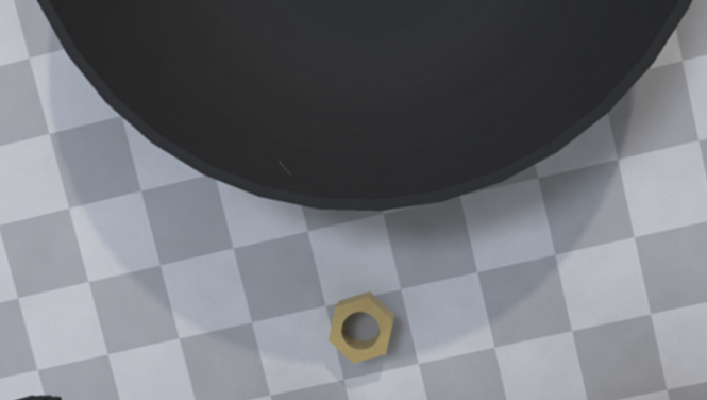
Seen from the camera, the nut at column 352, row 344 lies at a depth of 21.1 cm.
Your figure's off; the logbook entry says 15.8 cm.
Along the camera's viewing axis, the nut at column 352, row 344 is 15.8 cm out.
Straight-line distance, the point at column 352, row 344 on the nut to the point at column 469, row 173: 5.7 cm.
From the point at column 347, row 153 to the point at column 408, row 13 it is 4 cm.
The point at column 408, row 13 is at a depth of 15.3 cm.
